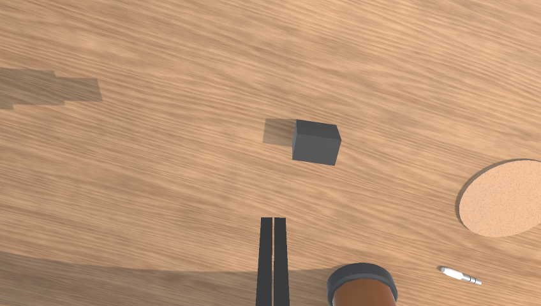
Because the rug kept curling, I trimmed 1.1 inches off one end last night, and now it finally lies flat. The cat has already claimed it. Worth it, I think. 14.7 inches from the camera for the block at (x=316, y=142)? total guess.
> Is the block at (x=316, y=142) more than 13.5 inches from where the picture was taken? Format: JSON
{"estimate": false}
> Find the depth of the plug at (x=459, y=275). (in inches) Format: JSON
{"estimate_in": 14.9}
